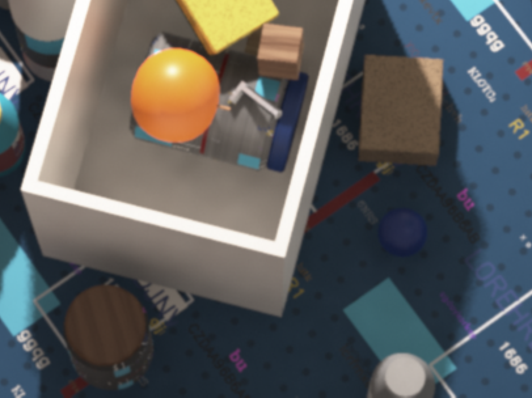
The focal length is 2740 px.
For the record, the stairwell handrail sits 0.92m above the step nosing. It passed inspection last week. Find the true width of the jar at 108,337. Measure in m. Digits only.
0.07
